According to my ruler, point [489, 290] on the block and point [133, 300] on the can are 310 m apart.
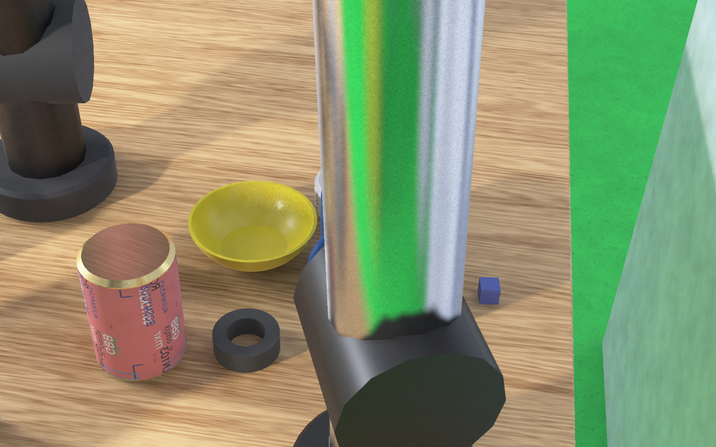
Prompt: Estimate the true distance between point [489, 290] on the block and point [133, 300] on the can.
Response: That 310 m doesn't fit this picture. I'd estimate 310 millimetres.

